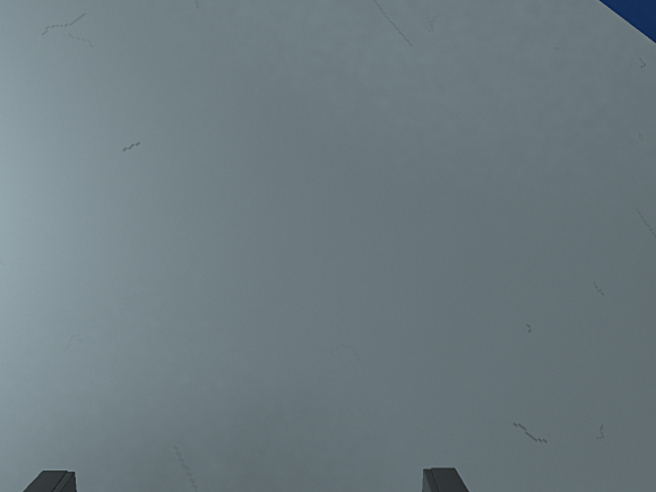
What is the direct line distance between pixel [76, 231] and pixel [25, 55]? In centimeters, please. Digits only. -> 6.1
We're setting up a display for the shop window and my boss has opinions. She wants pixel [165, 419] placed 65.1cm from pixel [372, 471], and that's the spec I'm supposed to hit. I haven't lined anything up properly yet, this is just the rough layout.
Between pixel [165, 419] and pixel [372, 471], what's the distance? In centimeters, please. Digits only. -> 6
